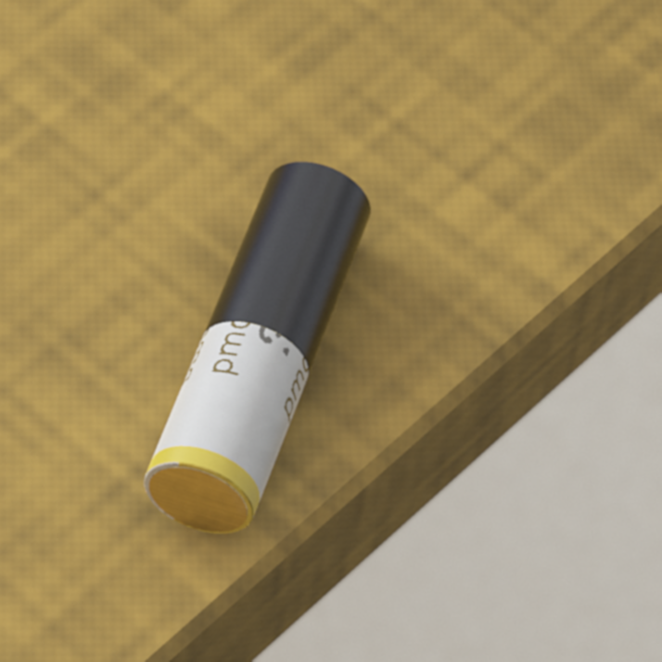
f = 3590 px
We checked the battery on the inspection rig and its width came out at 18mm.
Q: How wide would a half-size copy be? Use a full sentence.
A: Going by the figure you gave, it's 9mm.
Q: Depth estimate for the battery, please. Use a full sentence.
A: The distance between the lens and the battery is 576mm.
